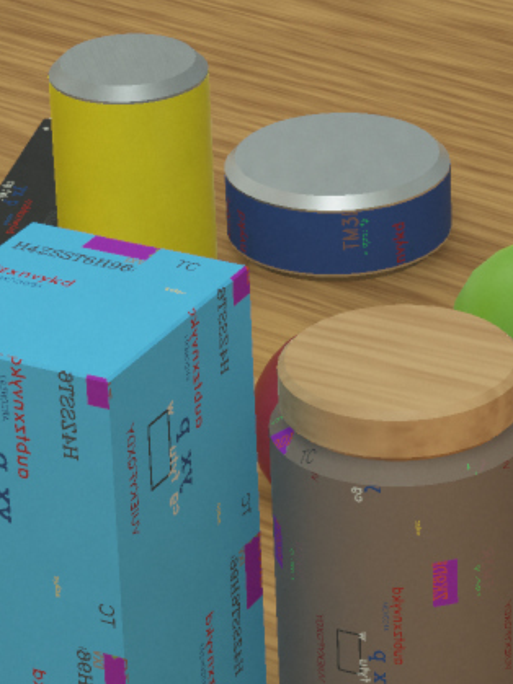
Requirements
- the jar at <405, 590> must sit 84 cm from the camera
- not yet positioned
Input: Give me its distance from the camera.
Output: 101.4 cm
